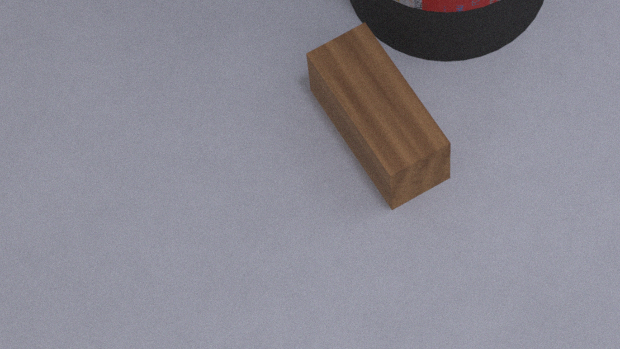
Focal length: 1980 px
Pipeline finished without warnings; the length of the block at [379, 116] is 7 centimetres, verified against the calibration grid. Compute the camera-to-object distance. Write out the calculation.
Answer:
Real span = 7.0 cm (your figure)
Opposite edges: (329, 41), (429, 189)
Span in the image = sqrt((429 - 329)**2 + (189 - 41)**2) = 179 px
Distance from the camera = focal length * real span / span in the image = 1980 * 7.0 / 179 = 77.4 cm
